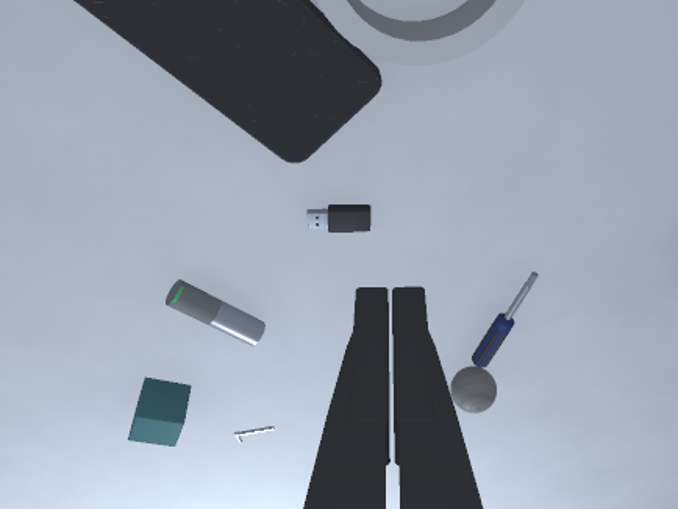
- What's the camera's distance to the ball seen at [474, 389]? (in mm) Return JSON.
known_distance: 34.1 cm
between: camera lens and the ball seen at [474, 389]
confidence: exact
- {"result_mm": 341}
